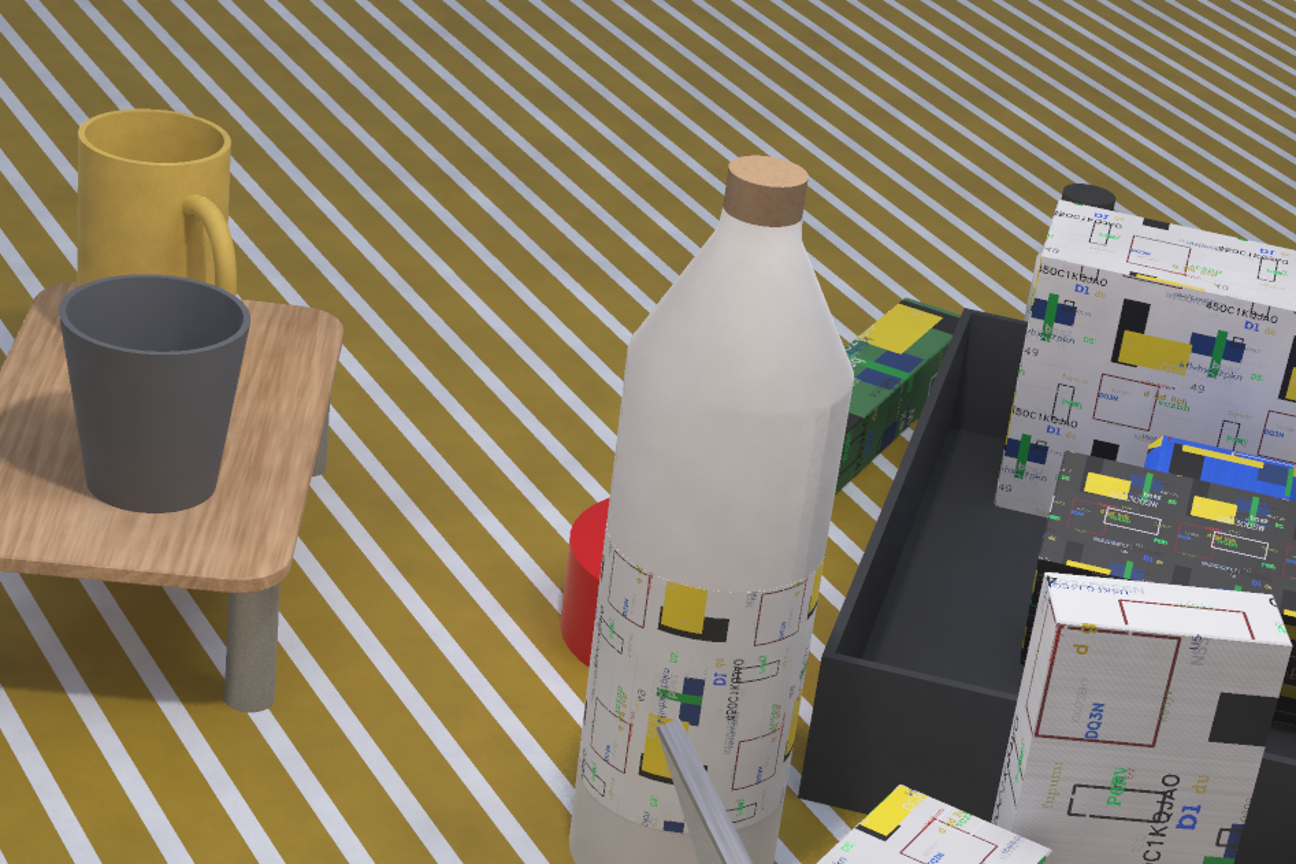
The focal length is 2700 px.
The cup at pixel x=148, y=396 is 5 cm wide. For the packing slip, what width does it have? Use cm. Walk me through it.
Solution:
True span ≈ 5.0 cm (given)
There's nothing to calculate: the width is 5.0 cm.
